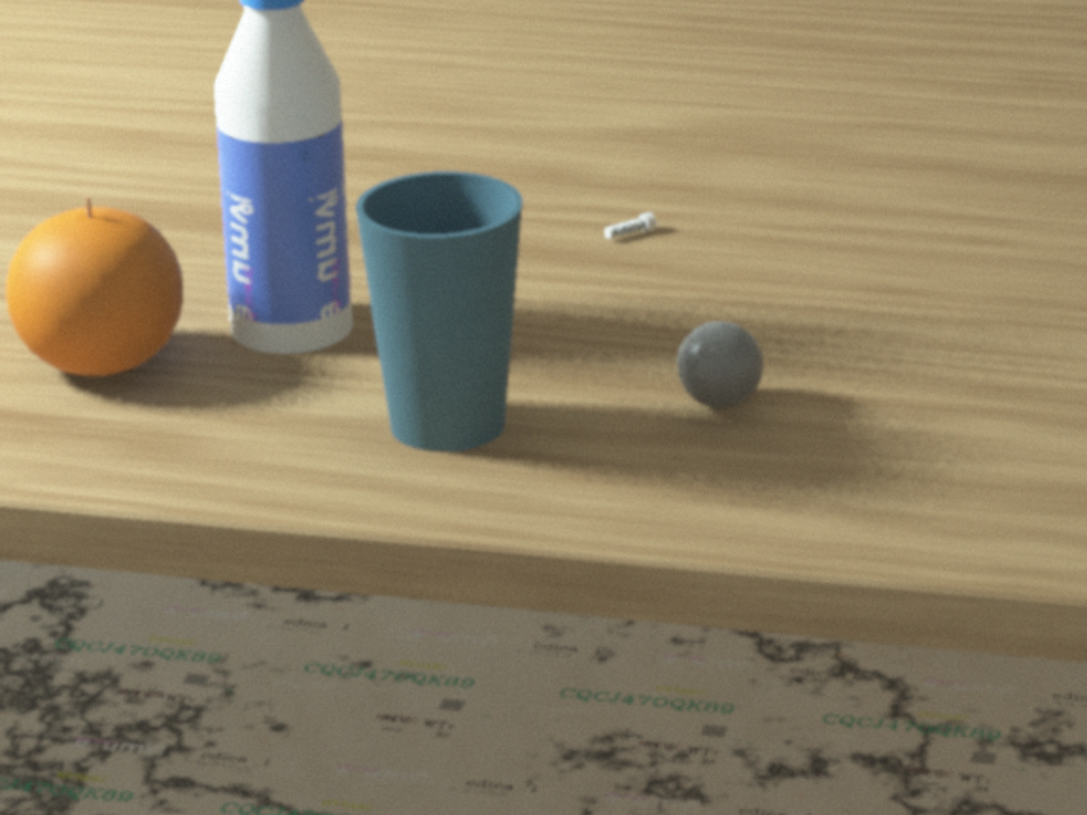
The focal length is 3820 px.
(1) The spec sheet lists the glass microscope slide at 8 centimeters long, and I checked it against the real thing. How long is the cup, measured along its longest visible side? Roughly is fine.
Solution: around 13 centimeters
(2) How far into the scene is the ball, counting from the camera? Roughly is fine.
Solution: around 172 centimeters
